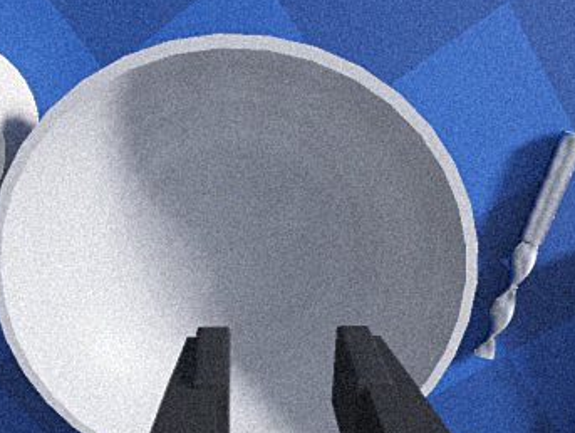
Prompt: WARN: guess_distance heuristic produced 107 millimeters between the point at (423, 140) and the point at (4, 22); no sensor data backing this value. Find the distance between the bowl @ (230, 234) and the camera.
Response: 207 millimeters

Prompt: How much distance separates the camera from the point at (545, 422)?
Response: 242 millimeters

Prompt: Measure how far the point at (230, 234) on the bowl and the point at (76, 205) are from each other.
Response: 48 millimeters

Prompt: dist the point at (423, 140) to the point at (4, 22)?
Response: 121 millimeters

